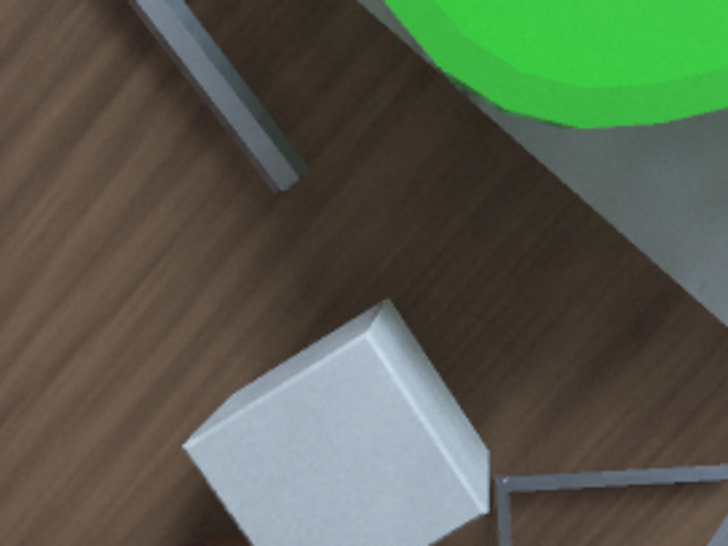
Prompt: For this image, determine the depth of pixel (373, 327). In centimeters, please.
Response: 16.1

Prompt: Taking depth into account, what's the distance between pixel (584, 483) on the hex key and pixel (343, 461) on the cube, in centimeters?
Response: 5

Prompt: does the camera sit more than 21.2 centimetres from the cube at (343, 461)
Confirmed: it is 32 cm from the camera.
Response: Yes.

